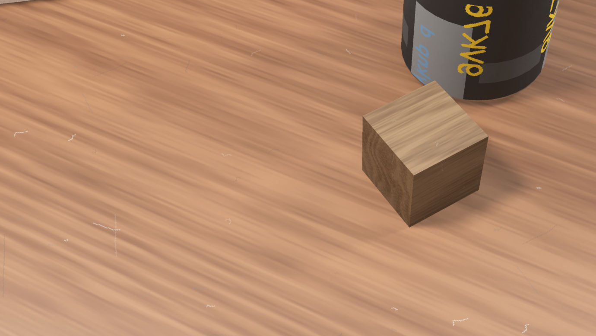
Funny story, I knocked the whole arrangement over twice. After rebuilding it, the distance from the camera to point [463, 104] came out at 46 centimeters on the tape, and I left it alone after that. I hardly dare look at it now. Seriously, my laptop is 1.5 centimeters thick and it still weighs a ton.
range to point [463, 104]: 46 centimeters.
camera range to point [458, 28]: 42 centimeters.
